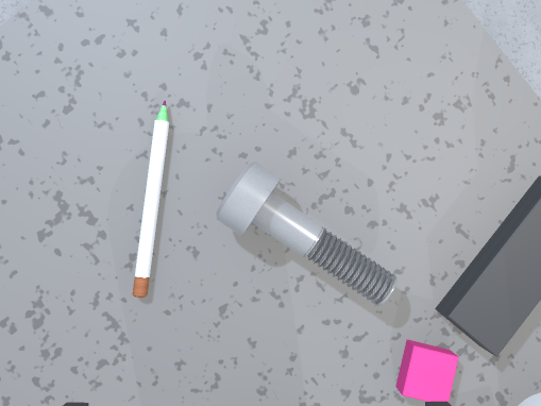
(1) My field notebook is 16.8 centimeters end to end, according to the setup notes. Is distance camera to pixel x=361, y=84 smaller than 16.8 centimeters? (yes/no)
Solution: No
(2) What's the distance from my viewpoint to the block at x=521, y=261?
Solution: The camera sees the block at x=521, y=261 at a depth of 23.1 centimeters.
